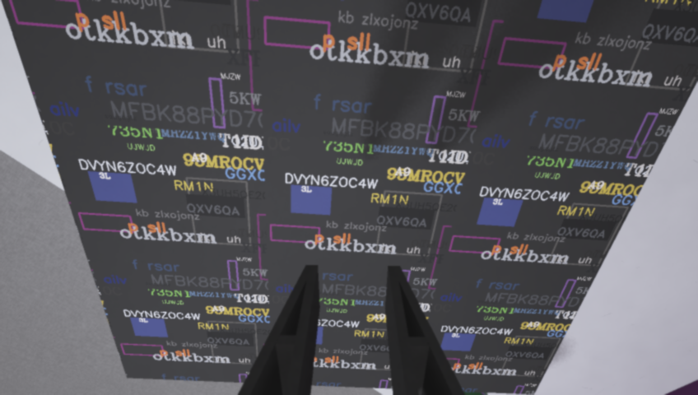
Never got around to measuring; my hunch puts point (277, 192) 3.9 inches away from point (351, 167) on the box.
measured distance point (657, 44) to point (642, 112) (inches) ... 0.9
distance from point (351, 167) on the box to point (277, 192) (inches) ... 1.3
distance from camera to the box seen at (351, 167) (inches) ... 5.6
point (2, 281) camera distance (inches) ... 58
